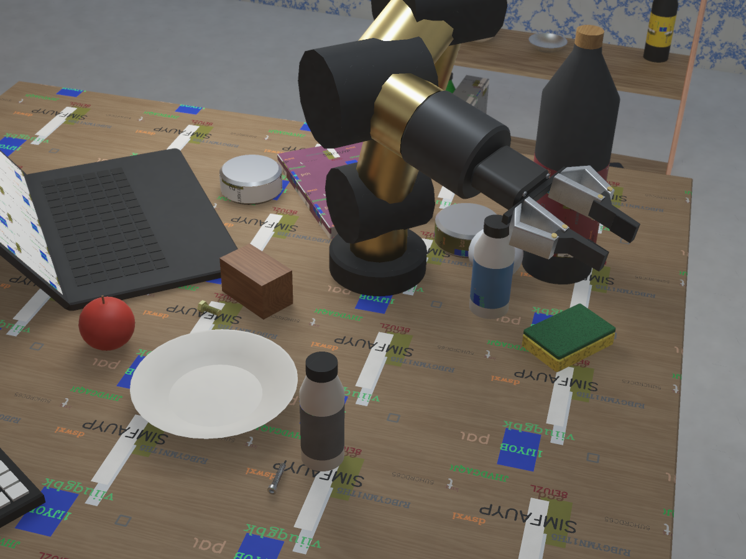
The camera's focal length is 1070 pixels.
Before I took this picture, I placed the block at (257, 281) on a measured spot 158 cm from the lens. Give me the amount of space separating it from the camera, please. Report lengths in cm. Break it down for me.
Depth = 158.0 cm (given)
There's nothing to calculate: the depth is 158.0 cm.
